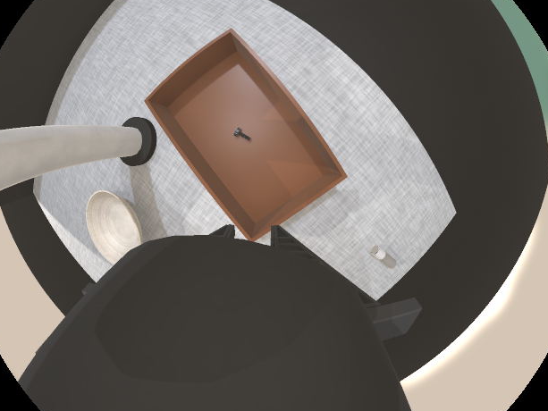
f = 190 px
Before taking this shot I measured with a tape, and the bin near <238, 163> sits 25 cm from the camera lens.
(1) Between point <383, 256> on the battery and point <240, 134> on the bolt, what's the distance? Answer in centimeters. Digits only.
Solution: 28.5
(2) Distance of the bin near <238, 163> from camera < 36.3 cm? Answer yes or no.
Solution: yes
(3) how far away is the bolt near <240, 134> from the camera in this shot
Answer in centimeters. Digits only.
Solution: 23.2
